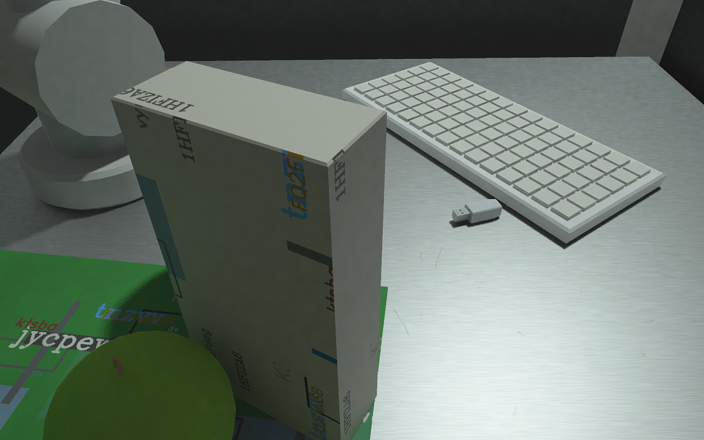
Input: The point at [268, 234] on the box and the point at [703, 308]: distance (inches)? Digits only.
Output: 12.2
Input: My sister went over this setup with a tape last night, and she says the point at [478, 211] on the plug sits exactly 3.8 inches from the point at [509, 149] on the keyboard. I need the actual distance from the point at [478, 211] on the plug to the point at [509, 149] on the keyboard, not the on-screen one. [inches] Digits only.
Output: 3.8
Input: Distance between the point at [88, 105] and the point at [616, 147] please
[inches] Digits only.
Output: 18.3
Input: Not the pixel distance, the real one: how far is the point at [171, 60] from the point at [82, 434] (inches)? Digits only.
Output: 26.9
